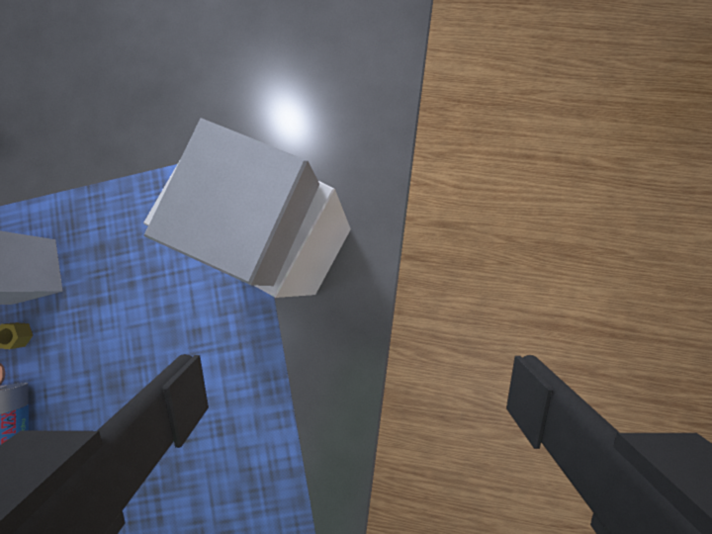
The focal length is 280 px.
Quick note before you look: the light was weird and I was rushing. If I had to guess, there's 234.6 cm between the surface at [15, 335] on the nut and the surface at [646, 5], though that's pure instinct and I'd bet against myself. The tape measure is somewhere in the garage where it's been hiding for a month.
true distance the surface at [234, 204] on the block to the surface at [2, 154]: 31.4 cm
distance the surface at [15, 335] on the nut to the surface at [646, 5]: 185 cm
